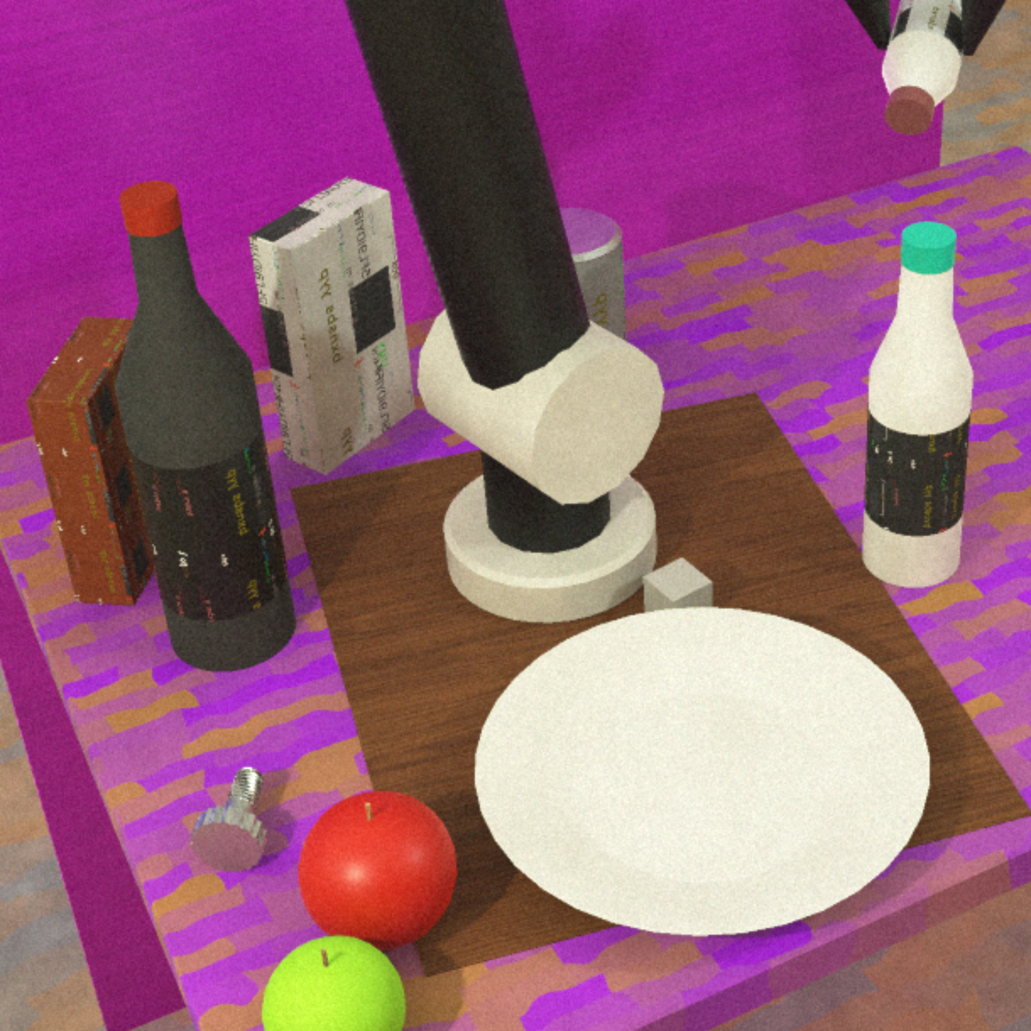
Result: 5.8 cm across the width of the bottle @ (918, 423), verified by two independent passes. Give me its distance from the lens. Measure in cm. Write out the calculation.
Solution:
Real size ≈ 5.8 cm, as given
Endpoints: (869, 402), (969, 406)
Size in pixels = √((969 - 869)² + (406 - 402)²) = 100 px
Focal length ≈ 1960 px
Distance from the camera = focal length · real size / size in pixels = 1960 · 5.8 / 100 = 113.7 cm
